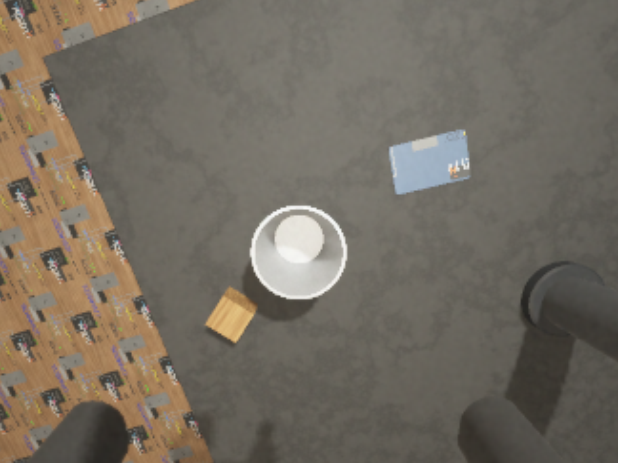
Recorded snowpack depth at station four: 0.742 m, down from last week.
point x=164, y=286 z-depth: 0.477 m
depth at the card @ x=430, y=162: 0.467 m
